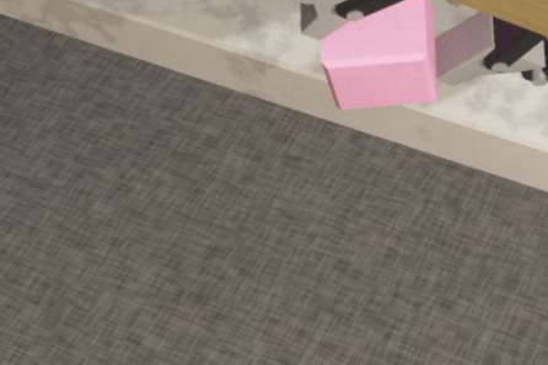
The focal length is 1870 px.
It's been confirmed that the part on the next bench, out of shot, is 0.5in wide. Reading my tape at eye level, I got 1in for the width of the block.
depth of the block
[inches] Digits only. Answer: 15.7
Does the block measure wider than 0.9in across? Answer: yes
